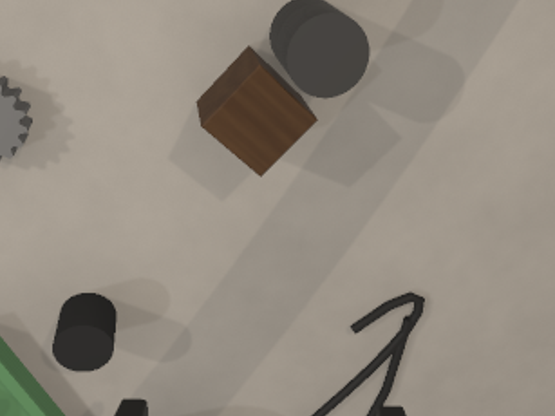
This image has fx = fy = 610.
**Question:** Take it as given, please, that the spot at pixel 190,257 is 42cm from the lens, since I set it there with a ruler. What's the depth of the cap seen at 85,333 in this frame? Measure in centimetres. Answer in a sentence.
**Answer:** That's 39cm.

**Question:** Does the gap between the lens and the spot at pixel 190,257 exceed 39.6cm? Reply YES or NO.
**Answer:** YES

